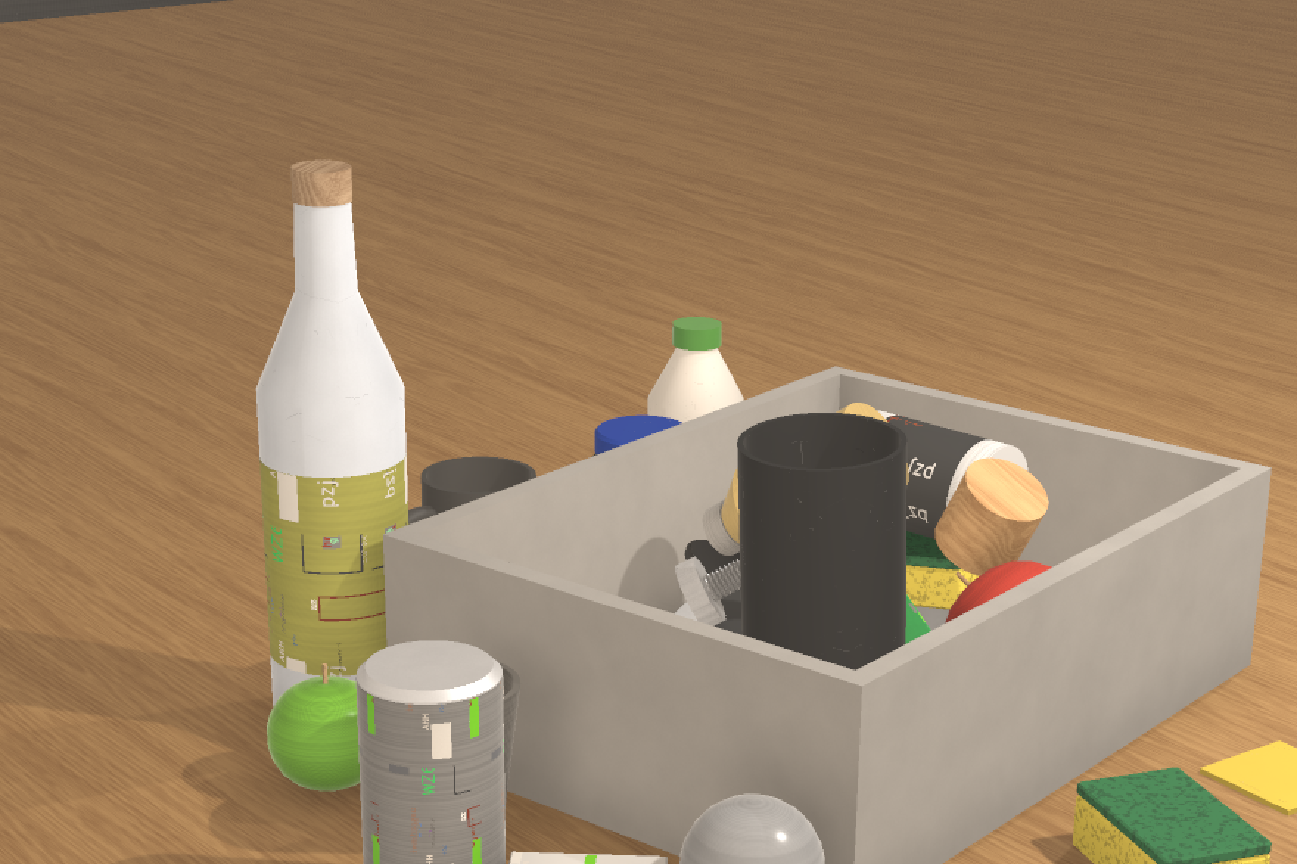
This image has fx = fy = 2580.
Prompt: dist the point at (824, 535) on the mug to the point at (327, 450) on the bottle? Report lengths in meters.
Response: About 0.26 m, straight-line.

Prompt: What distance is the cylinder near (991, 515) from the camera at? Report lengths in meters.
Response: Close to 1.36 m.

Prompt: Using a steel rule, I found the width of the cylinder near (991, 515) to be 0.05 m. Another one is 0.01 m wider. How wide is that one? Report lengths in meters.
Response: Going by the figure you gave, it's 0.06 m.

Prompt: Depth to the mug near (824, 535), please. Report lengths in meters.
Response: 1.34 m from the camera.

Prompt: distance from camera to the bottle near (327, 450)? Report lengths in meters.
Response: It's 1.4 m away.

